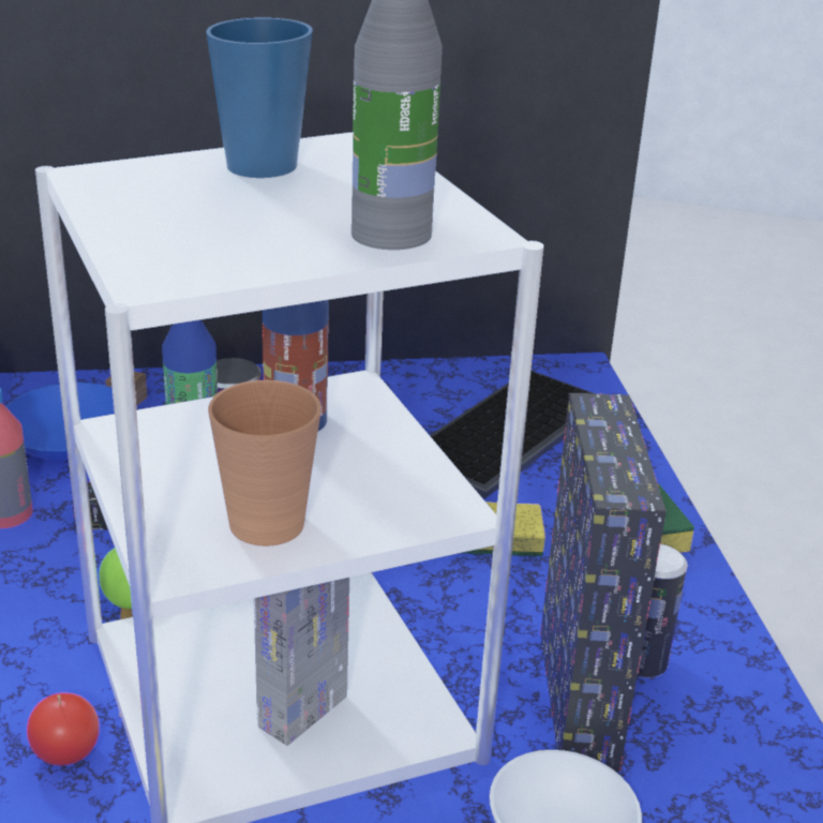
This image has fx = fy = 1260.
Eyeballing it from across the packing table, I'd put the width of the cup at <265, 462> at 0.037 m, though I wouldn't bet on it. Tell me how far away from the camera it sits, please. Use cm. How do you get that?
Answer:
Real size ≈ 7.4 cm
Edge pixels: (218, 463), (312, 463)
Size in pixels = 312 - 218 = 94 px
Distance = focal length * real size / size in pixels = 1260 * 7.4 / 94 = 99.2 cm
